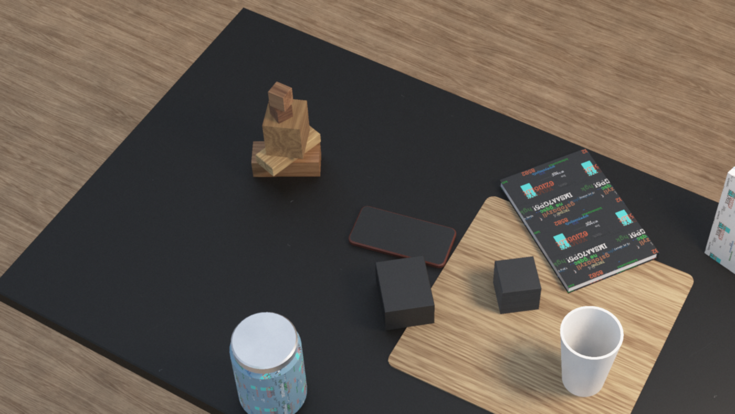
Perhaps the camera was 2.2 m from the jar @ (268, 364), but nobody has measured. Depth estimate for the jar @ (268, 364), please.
1.63 m
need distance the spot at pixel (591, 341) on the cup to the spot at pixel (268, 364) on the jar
0.42 m
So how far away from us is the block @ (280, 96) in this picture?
1.84 m
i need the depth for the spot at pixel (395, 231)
1.9 m
